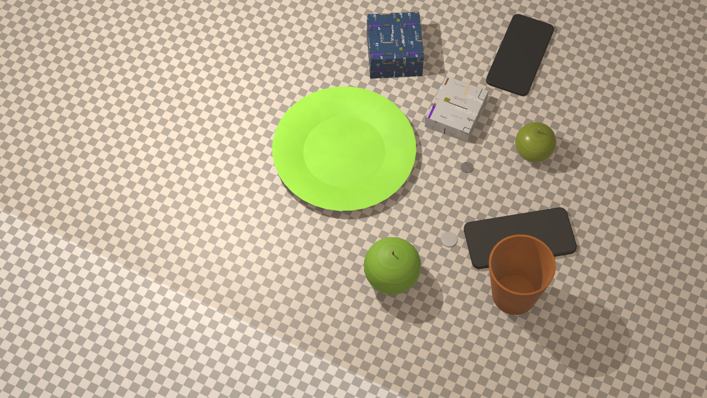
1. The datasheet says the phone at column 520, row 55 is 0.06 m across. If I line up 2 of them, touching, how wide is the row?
0.12 m.
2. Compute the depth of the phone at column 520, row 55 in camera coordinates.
1.74 m.
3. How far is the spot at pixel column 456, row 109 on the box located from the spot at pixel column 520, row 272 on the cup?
0.24 m.
